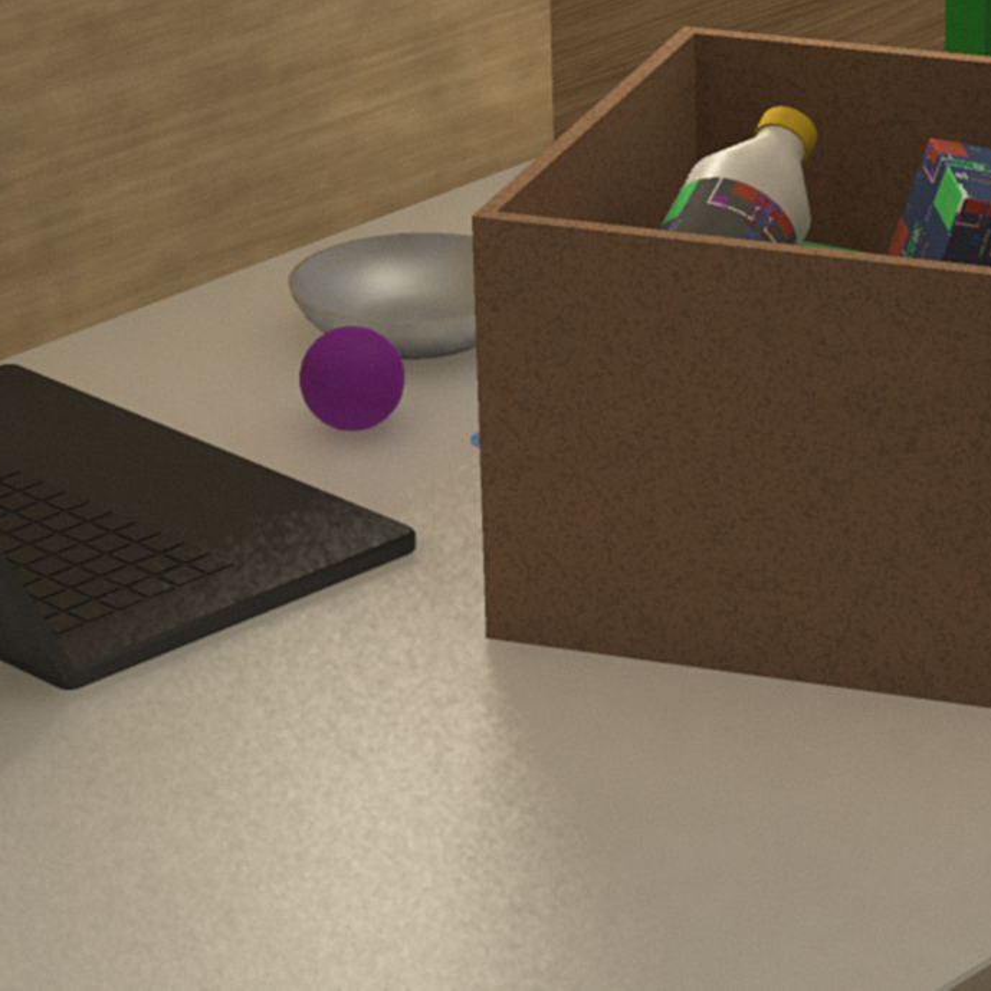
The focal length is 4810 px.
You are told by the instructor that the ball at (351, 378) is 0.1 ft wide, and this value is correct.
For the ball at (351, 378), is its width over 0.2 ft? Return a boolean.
false

